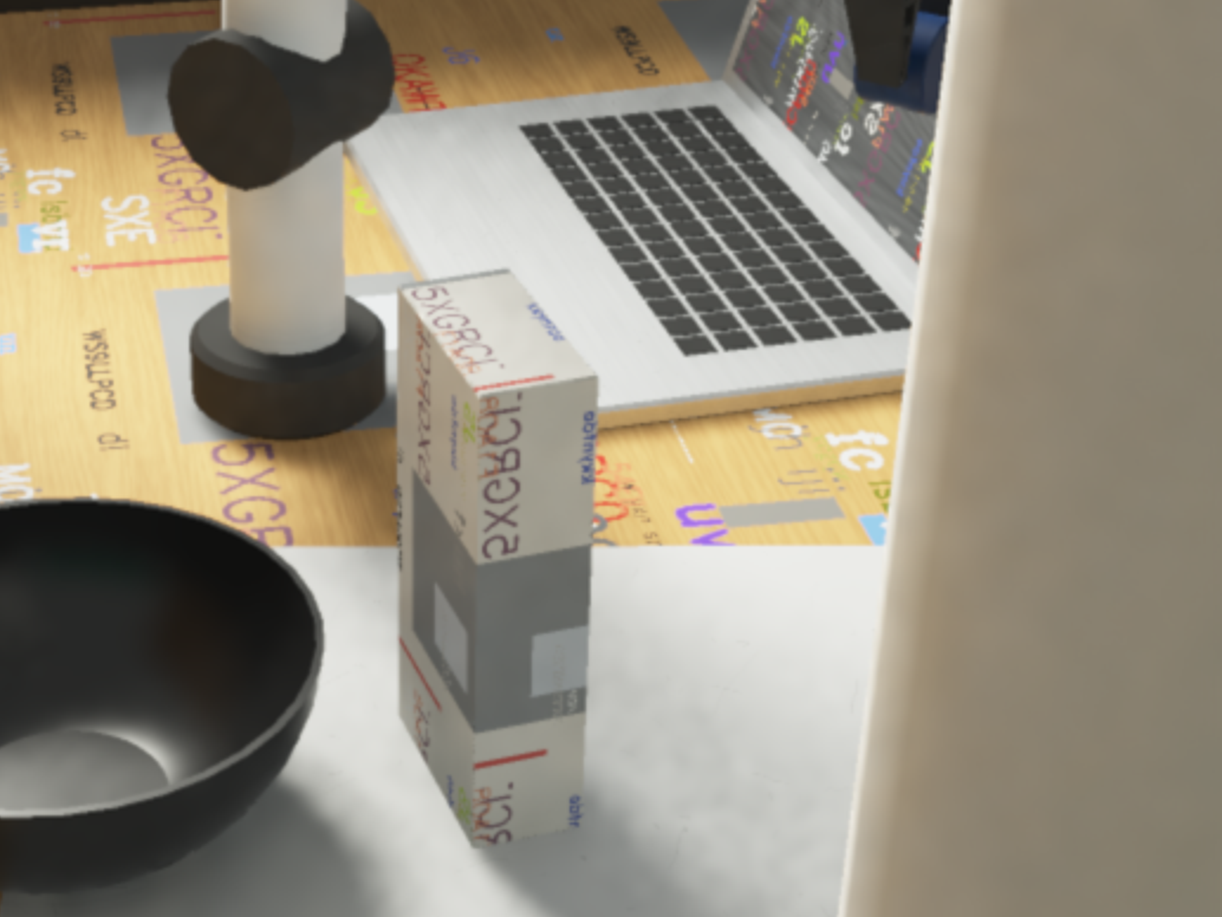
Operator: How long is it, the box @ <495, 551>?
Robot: 195 millimeters
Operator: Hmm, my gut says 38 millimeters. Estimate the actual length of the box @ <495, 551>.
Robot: 195 millimeters
